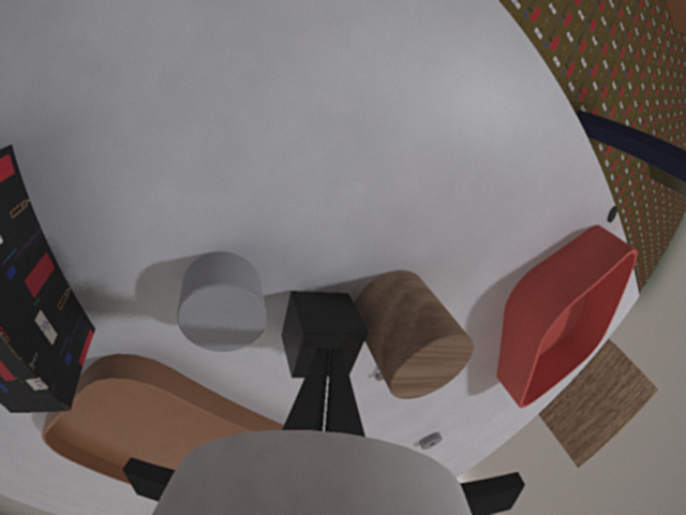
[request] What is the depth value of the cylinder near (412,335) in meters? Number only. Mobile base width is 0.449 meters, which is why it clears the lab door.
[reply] 0.145
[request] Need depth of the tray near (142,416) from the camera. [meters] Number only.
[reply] 0.185
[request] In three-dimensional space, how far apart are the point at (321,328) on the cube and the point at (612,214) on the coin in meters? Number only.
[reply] 0.315
